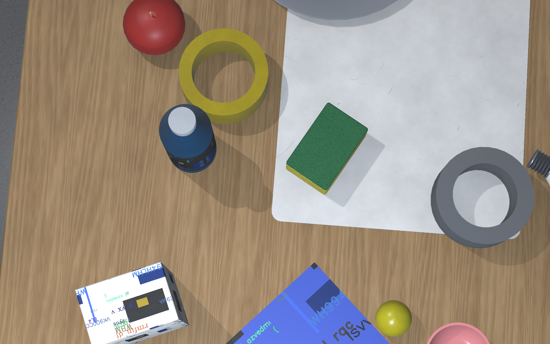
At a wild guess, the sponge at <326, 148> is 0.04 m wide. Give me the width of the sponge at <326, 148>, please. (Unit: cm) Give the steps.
Depth ≈ 139.9 cm
Edge pixels: (305, 134), (347, 162)
Size in the image = √((347 − 305)² + (162 − 134)²) = 50 px
Focal length ≈ 1180 px
Physical size = depth × size in the image ÷ focal length = 139.9 × 50 ÷ 1180 = 5.9 cm
